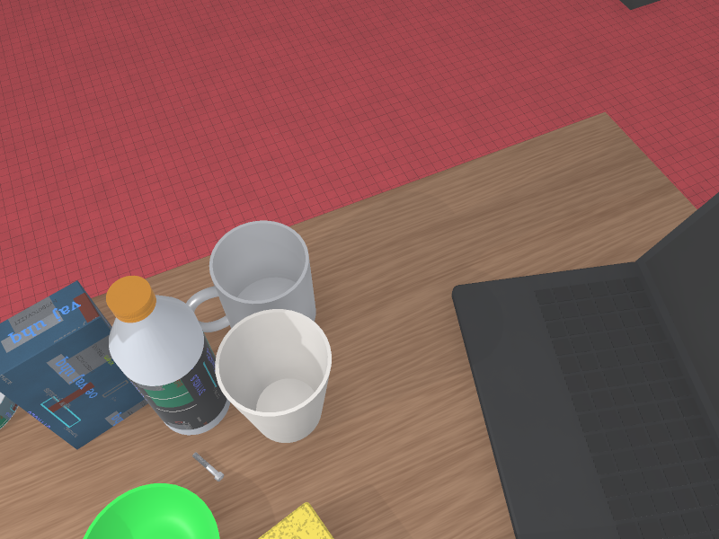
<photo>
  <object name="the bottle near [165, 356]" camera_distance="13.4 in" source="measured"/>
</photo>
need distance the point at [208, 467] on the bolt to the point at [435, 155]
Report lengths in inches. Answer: It comes to 40.9 in.
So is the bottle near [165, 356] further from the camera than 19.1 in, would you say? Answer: No
